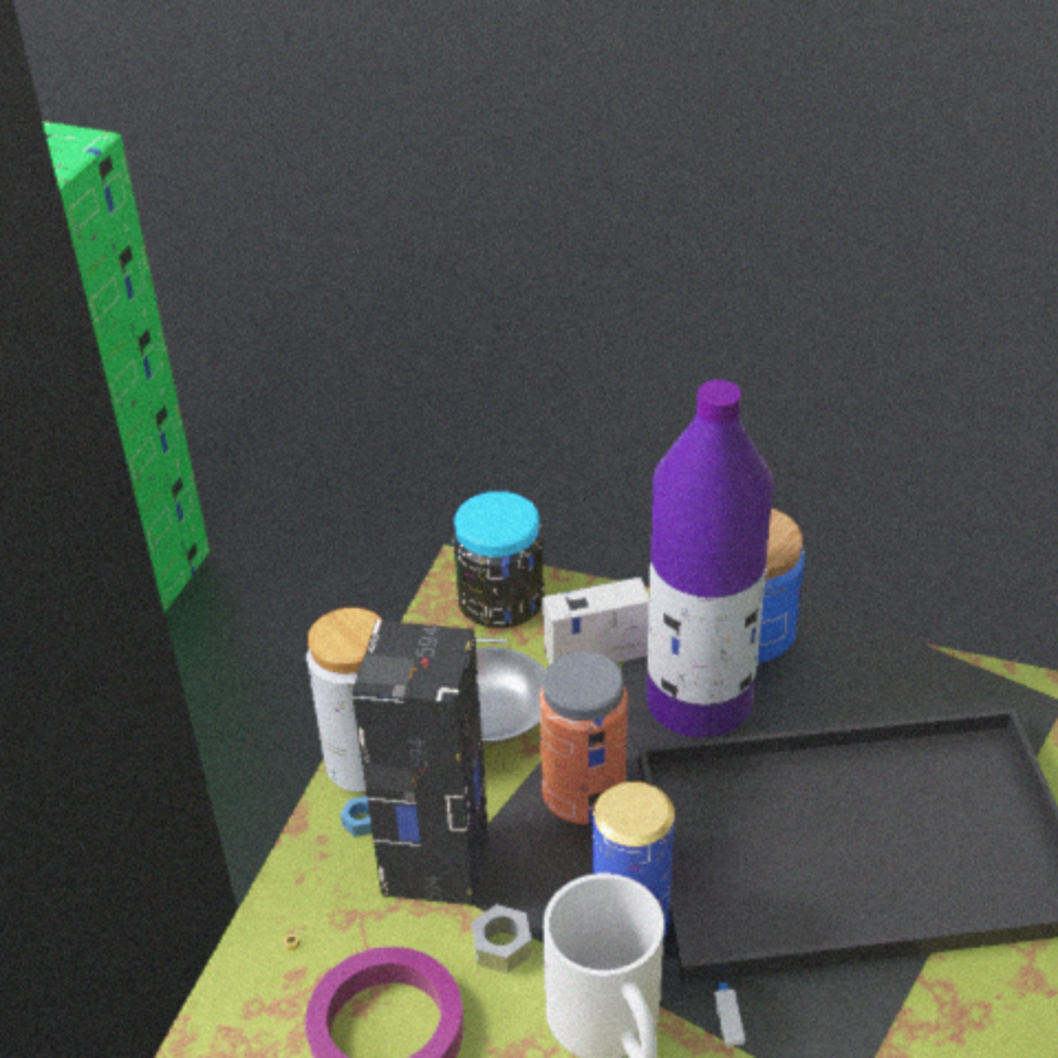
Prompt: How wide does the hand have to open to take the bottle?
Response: 85 millimetres

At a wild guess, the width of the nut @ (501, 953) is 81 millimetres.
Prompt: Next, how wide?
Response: 40 millimetres

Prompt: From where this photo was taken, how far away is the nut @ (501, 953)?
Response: 1099 millimetres

